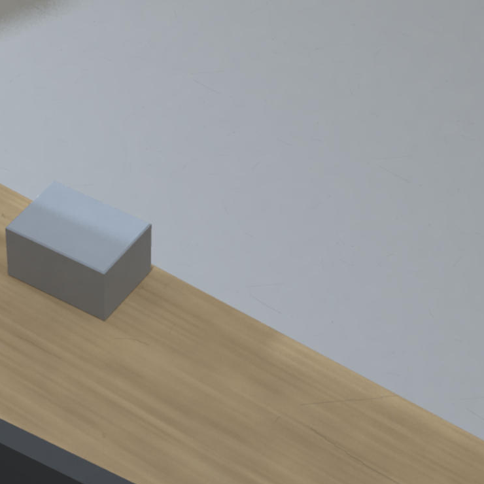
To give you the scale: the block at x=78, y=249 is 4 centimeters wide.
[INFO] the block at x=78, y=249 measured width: 4 centimeters
